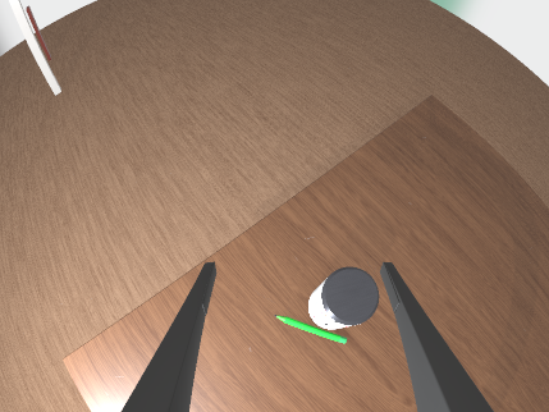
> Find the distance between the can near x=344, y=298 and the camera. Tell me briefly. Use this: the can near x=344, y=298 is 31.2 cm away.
Using the given value, 31.2 cm.
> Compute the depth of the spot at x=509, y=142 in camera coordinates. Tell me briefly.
159.3 cm.
